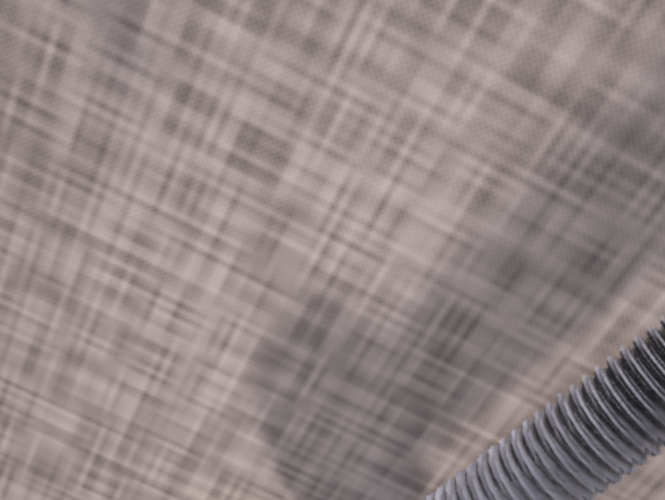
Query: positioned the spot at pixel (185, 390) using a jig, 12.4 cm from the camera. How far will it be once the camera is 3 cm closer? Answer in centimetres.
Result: That would be 9.4 cm.
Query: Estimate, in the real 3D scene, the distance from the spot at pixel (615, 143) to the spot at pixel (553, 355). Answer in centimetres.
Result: It comes to 3.7 cm.
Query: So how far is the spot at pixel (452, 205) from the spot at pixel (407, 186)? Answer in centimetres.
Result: 0.8 cm
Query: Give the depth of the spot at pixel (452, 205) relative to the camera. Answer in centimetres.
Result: The camera is 10.4 cm from the spot at pixel (452, 205).
